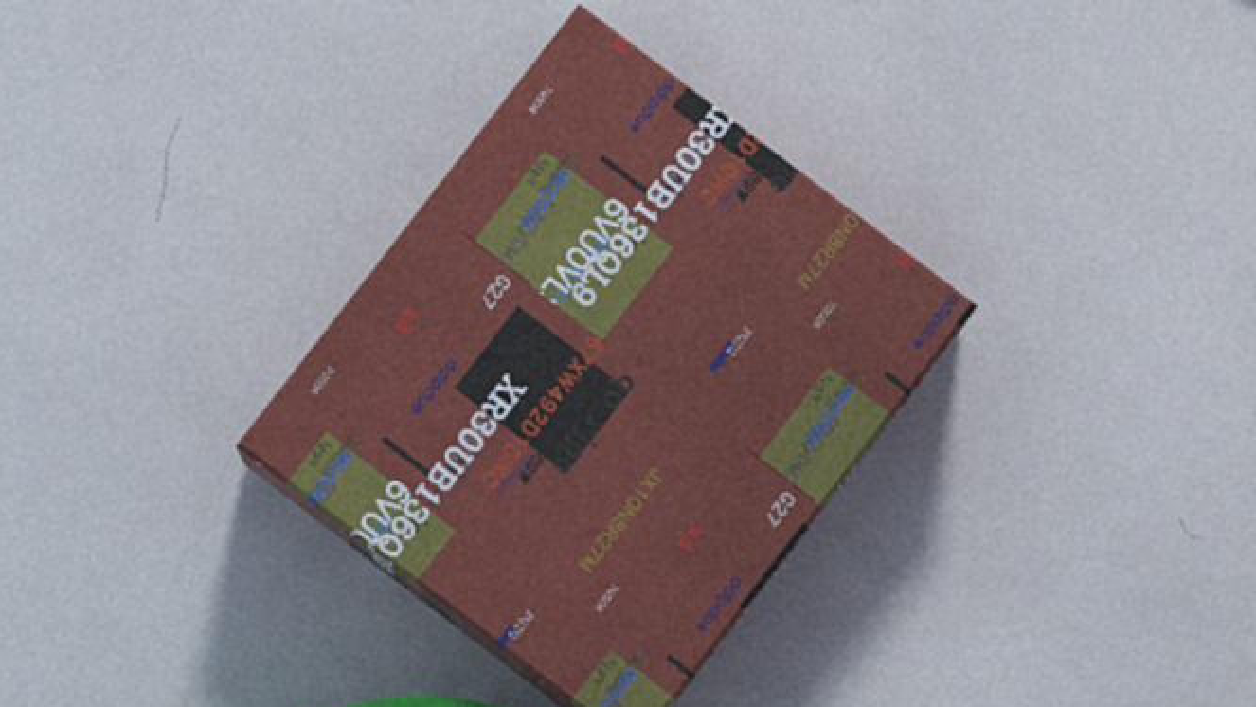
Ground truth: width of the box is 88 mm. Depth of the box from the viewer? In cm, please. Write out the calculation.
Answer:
Physical span ≈ 8.8 cm, as given
Edge pixels: (406, 228), (803, 533)
Span in pixels = sqrt((803 - 406)^2 + (533 - 228)^2) = 501 px
Focal length ≈ 5230 px
Depth = focal length * physical span / span in pixels = 5230 * 8.8 / 501 = 91.9 cm
